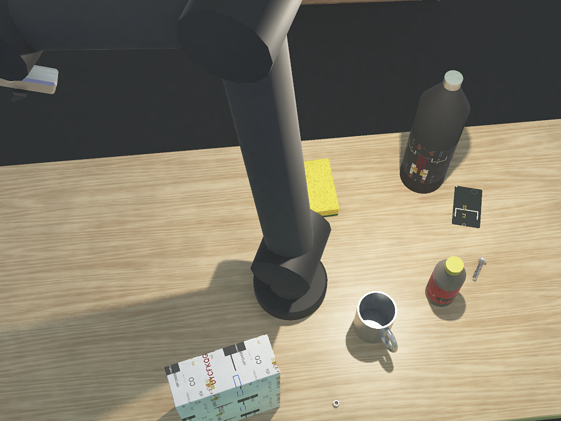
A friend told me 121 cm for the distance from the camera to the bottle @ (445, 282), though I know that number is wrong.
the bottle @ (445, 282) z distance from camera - 128 cm.
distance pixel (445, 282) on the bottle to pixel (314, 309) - 23.7 cm.
